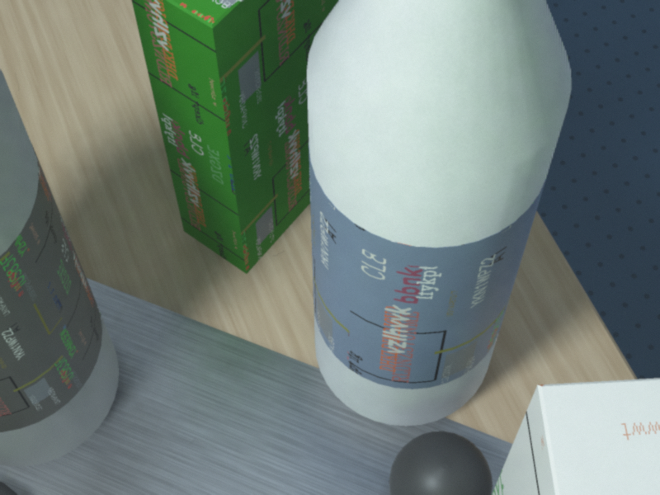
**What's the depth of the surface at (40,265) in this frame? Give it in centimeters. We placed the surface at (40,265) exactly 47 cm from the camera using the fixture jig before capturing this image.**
47 cm

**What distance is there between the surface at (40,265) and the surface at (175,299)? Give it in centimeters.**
18.9 cm

